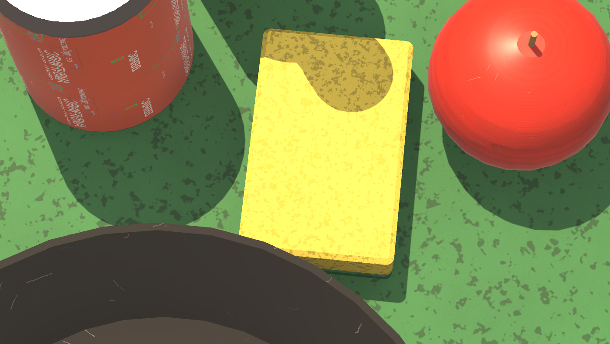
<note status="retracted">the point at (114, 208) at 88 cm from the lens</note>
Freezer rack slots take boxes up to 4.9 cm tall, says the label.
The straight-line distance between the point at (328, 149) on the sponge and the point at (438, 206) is 5.4 cm.
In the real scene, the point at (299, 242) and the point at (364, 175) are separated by 3.7 cm, point to point.
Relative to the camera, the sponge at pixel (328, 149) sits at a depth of 69.1 cm.
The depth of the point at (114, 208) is 71.1 cm.
